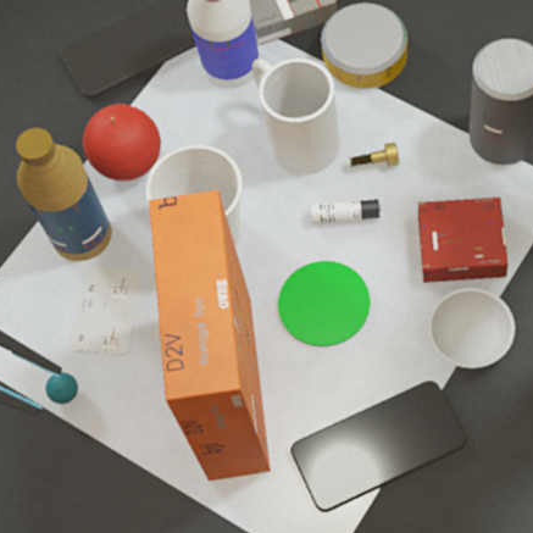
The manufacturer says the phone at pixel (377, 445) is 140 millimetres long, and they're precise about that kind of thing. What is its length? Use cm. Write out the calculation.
Physical size = 14.0 cm, as given
There's nothing to calculate: the length is 14.0 cm.
